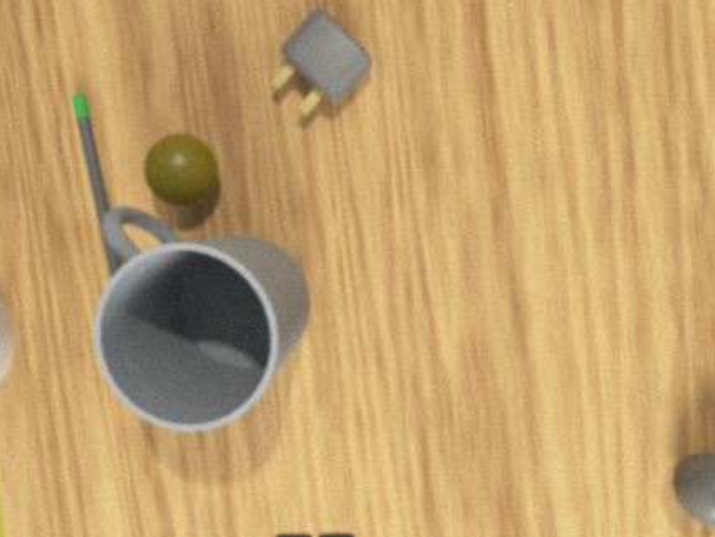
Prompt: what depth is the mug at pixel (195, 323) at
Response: 14.1 inches

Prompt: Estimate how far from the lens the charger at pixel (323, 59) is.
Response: 12.7 inches

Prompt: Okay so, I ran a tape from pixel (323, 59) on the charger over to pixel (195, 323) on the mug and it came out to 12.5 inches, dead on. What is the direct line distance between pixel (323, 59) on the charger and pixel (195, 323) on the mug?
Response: 12.5 inches

